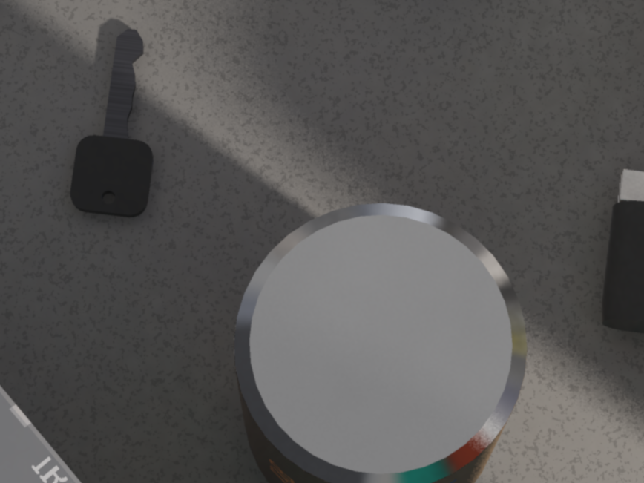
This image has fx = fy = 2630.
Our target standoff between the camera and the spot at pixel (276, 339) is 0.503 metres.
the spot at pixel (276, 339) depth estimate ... 0.661 metres.
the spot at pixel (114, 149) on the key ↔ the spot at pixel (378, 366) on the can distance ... 0.154 metres.
